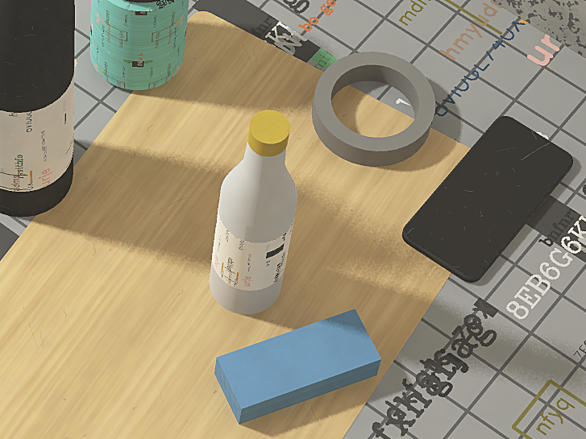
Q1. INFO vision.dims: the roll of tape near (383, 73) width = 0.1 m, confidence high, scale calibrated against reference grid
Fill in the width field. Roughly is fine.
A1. 0.1 m

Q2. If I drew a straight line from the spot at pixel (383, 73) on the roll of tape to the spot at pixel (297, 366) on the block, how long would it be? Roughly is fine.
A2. 0.3 m

